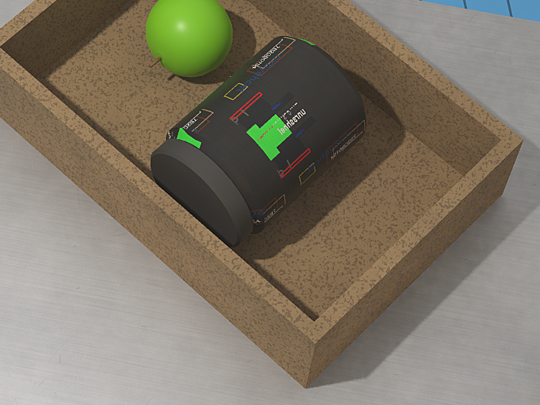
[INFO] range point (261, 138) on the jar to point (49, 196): 16.5 centimeters
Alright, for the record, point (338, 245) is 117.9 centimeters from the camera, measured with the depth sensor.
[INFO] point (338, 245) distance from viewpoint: 117.9 centimeters
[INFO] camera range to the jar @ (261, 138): 111.3 centimeters
